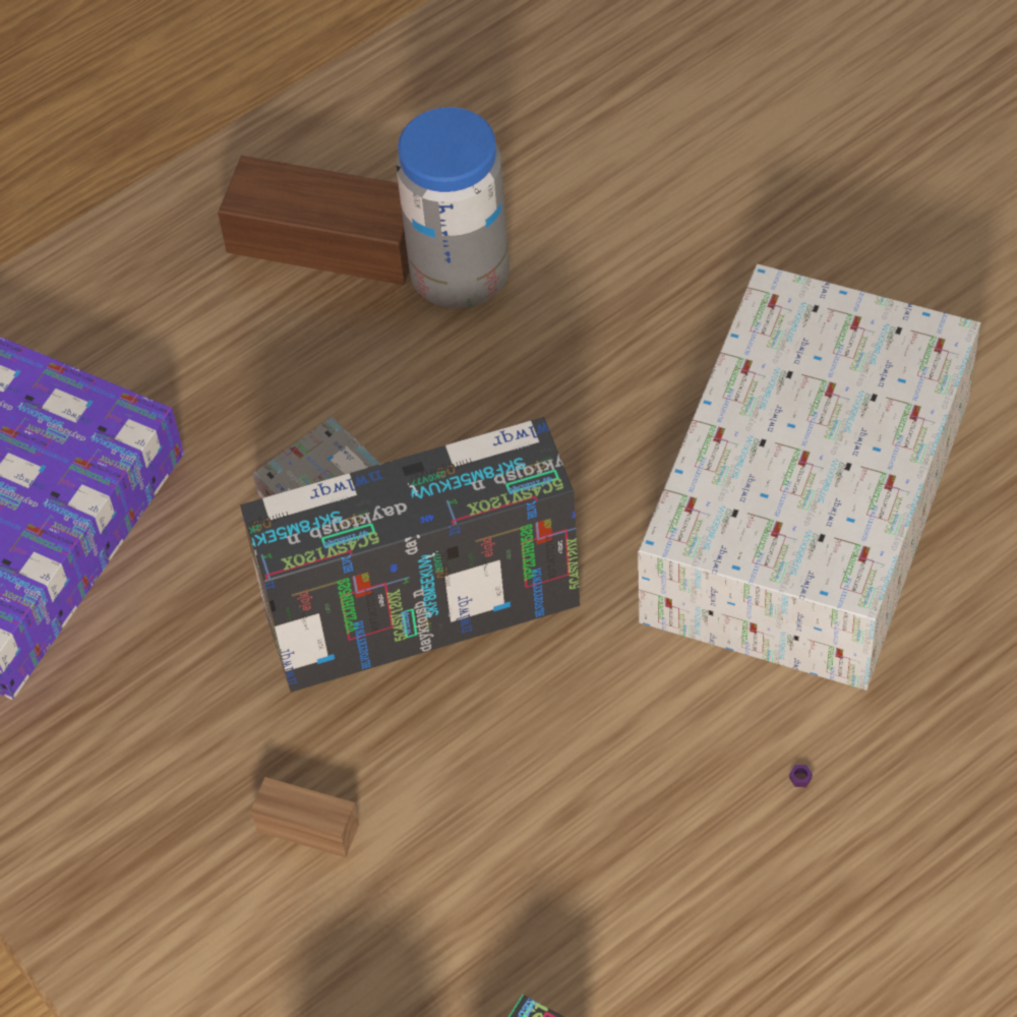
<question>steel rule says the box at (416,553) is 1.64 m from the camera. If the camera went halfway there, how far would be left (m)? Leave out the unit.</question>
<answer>0.82</answer>
